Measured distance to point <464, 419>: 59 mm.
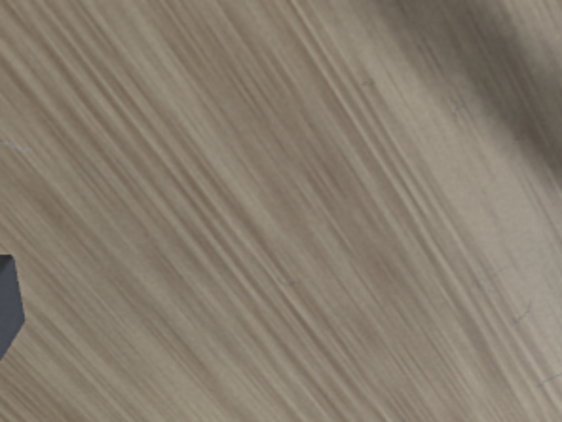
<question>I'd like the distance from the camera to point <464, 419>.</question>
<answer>59 mm.</answer>
